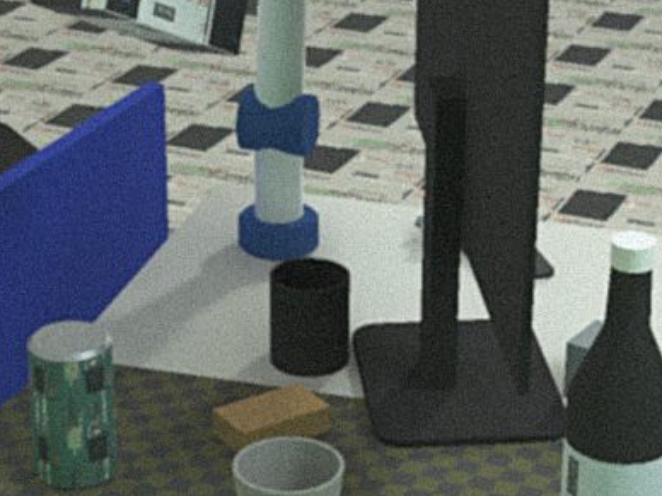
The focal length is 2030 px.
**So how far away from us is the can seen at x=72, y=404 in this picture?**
1.6 metres

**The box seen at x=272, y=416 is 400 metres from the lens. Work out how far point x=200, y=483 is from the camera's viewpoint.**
1.64 metres

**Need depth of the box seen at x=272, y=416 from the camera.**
It looks closer to 1.69 metres, so I'd double-check that 400 metres.

